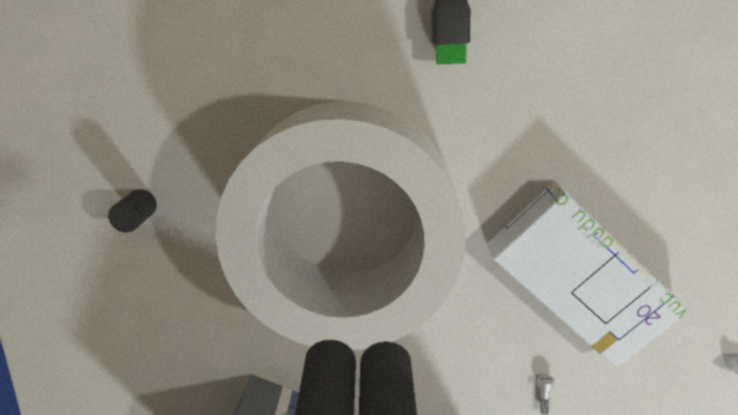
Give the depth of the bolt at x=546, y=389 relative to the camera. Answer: The bolt at x=546, y=389 sits 12.8 inches from the camera.
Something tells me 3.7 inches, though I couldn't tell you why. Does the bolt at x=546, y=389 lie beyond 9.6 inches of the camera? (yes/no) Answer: yes
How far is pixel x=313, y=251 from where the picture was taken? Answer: Measured from the camera, pixel x=313, y=251 is 12.3 inches away.
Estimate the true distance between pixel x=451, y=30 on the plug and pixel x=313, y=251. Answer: In the real scene, pixel x=451, y=30 on the plug and pixel x=313, y=251 are separated by 5.3 inches, point to point.
